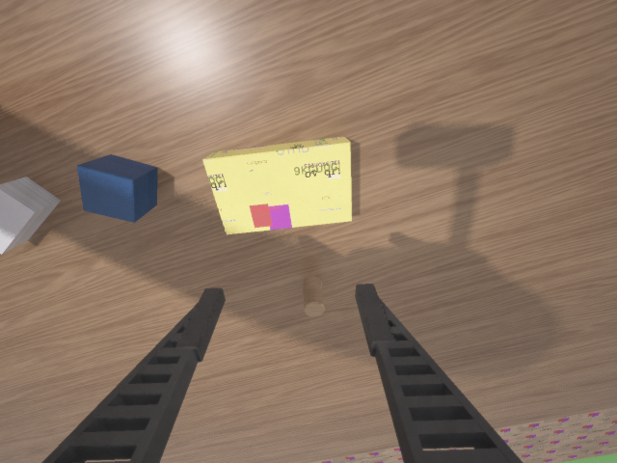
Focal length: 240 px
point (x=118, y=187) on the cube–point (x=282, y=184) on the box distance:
0.124 m
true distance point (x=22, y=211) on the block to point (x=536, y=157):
0.45 m
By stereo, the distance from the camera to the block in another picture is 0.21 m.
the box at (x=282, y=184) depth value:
0.195 m
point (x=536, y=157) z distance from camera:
0.221 m
